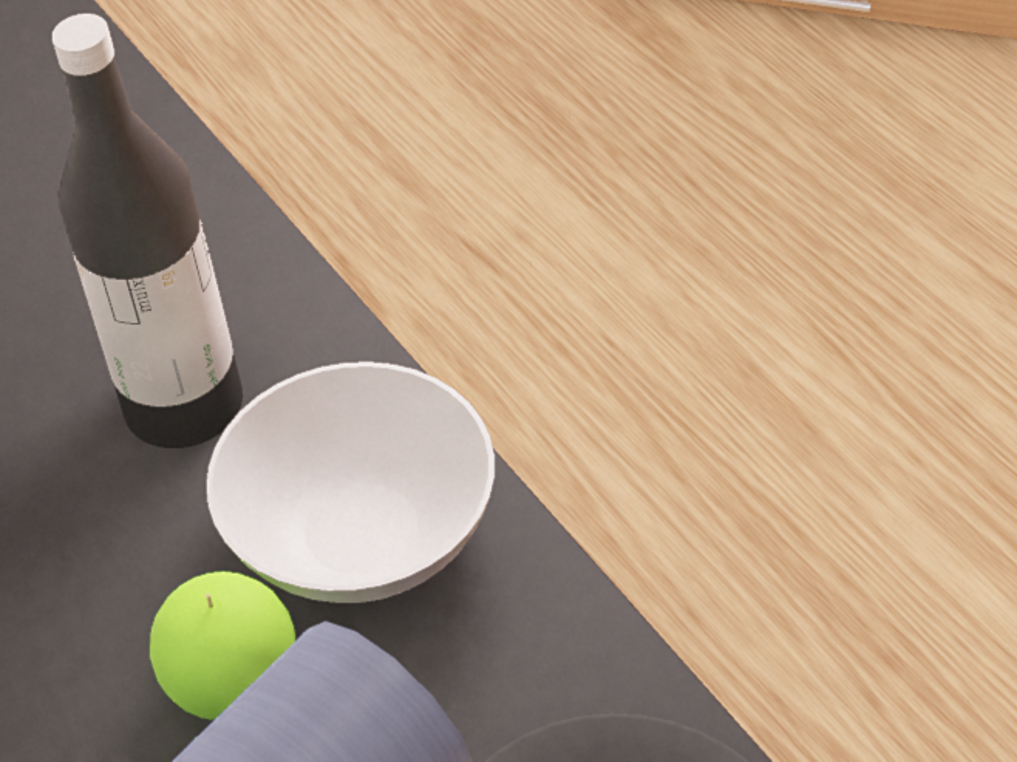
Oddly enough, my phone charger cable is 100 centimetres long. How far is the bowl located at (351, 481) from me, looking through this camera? 132 centimetres.
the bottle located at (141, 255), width 7 centimetres.
